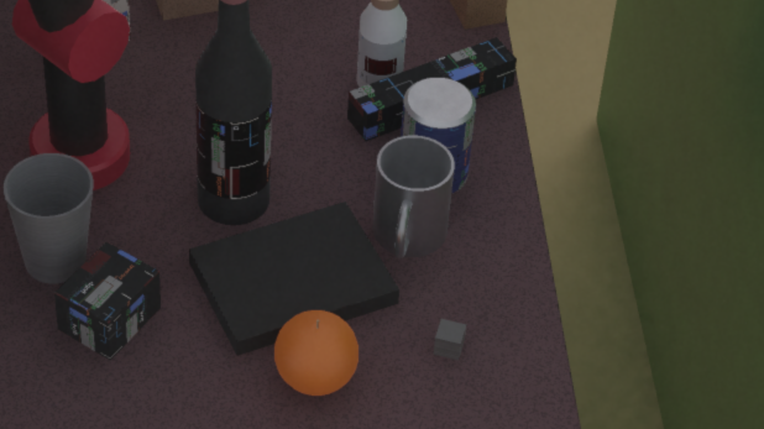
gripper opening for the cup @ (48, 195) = 0.08 meters
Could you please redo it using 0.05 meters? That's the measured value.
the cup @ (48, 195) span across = 0.05 meters
